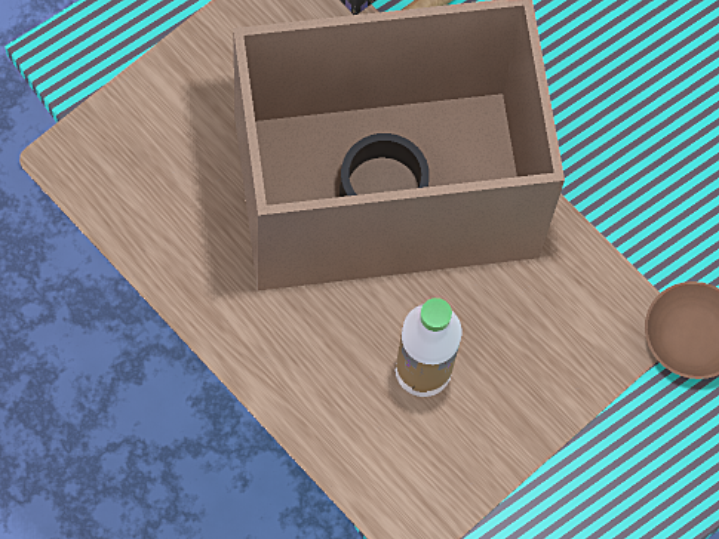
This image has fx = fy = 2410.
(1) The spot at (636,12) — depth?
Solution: 8.7 feet
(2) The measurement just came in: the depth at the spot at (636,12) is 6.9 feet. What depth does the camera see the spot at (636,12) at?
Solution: 6.9 feet
